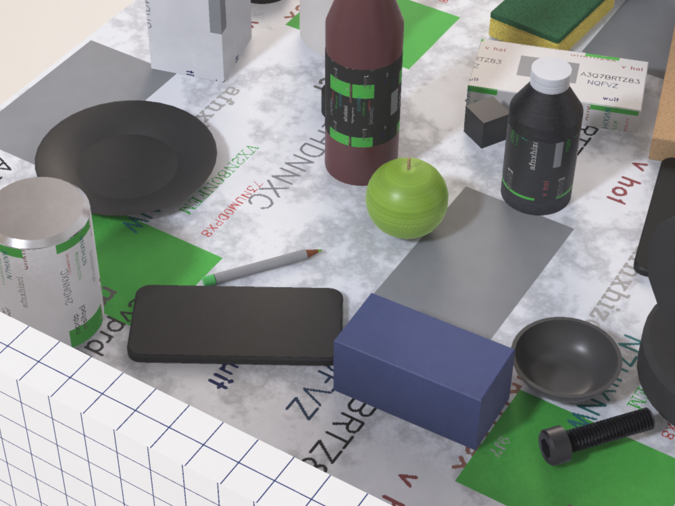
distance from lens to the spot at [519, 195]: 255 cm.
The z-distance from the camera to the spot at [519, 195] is 255 cm.
